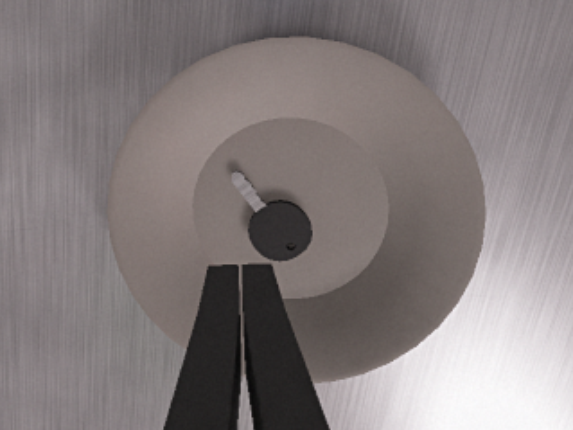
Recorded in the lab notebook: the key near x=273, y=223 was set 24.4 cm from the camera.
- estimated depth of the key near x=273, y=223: 24.4 cm
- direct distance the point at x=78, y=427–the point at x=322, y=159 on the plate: 22.6 cm
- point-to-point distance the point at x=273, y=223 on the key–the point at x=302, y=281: 3.7 cm
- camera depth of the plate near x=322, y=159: 23.4 cm
